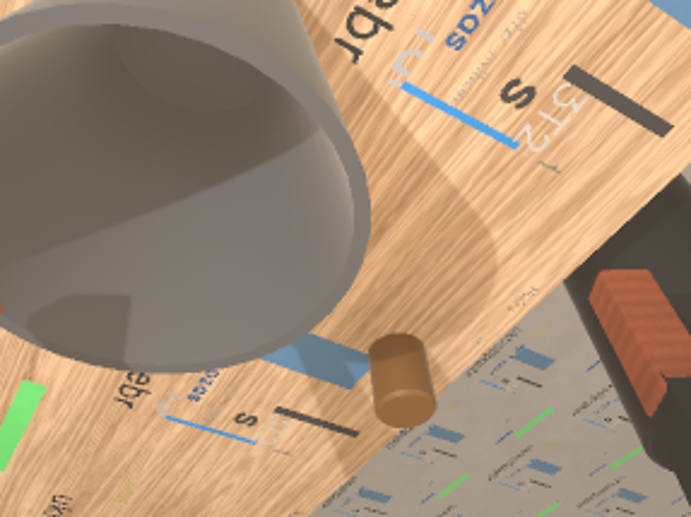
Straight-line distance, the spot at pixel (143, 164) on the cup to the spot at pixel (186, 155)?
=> 1.3 cm.
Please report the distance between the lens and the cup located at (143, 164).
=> 16.6 cm.
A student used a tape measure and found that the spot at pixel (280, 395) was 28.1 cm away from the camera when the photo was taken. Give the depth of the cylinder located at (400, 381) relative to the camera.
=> 23.9 cm.
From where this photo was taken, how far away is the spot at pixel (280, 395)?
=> 28.1 cm.
